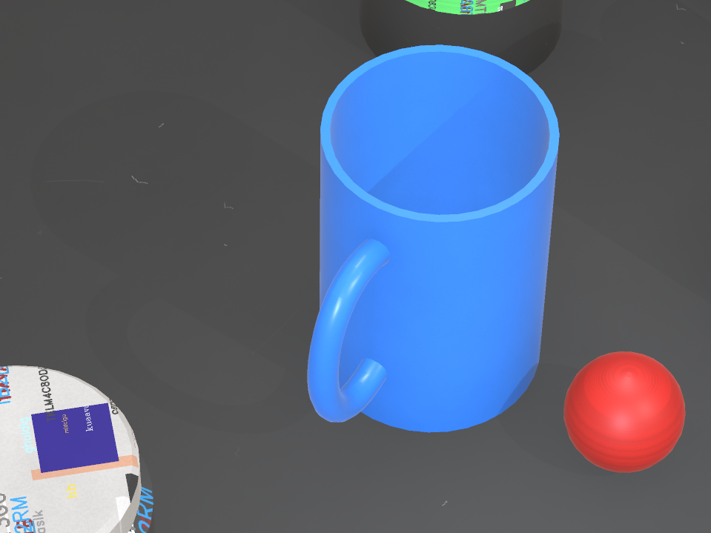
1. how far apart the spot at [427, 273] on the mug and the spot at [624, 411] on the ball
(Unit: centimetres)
The distance is about 8.2 cm.
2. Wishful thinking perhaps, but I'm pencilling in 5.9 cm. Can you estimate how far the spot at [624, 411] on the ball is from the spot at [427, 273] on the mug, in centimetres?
I'd say 8.2 cm.
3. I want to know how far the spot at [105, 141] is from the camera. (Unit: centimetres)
Its depth is about 116.6 cm.
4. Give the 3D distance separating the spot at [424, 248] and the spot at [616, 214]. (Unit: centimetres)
15.3 cm
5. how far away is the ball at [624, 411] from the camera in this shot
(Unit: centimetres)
The ball at [624, 411] sits about 104.6 cm away.
